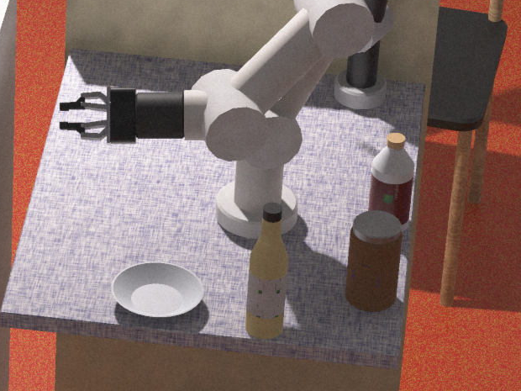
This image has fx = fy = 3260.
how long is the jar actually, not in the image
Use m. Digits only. 0.16
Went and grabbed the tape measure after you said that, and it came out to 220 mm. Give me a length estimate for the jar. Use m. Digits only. 0.22
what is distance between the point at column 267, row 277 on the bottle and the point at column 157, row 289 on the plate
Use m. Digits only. 0.31
